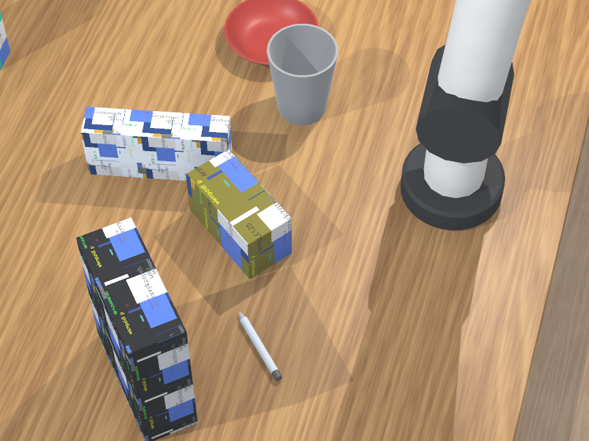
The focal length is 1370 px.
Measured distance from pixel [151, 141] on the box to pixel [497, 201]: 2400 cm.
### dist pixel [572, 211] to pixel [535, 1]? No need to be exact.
81 cm

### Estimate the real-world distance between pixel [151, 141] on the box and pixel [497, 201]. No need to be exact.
It looks closer to 42 cm, so I'd double-check that 2400 cm.

